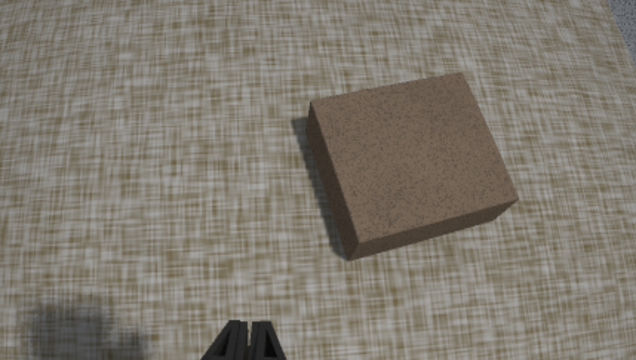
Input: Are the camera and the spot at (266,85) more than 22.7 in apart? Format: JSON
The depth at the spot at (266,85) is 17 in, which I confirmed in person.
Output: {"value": false}
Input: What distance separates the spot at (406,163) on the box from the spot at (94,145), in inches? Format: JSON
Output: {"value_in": 9.5}
